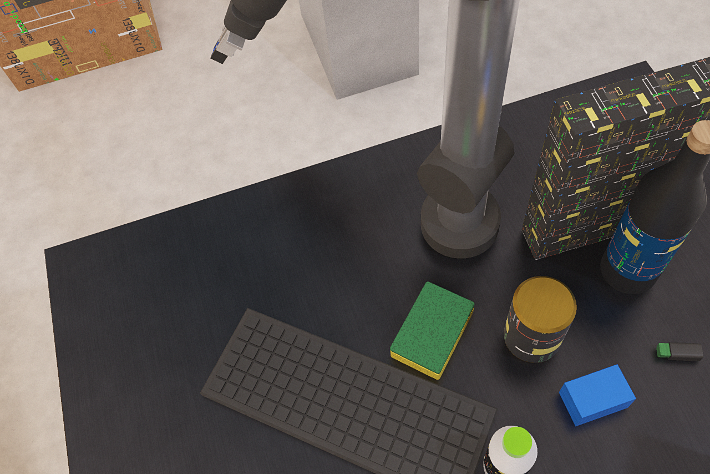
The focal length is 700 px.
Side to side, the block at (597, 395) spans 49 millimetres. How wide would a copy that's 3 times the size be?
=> 147 millimetres
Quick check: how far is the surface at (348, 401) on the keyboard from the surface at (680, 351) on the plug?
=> Approx. 404 millimetres
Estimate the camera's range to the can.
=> Approx. 779 millimetres
